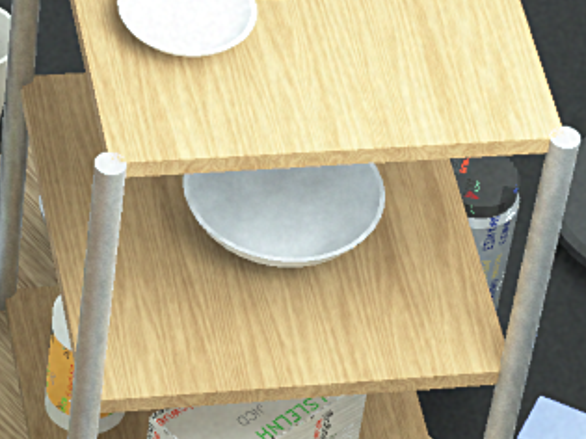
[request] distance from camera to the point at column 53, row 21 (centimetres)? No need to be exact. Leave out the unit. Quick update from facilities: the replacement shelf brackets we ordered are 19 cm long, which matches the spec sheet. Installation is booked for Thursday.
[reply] 280
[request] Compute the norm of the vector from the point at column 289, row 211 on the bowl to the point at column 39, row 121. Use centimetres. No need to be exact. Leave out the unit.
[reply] 17
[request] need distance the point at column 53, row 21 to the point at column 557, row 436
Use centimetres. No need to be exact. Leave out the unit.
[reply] 53
